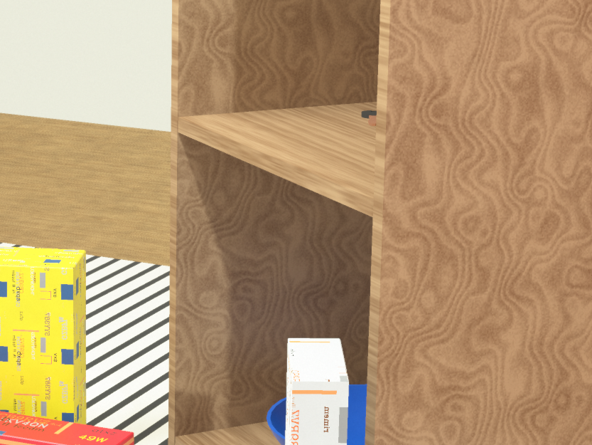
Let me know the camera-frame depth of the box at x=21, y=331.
5 feet
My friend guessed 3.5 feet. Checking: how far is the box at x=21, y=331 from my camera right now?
5 feet
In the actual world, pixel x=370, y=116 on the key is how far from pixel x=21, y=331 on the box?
1.1 feet
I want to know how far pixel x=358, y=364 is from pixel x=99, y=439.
0.9 feet
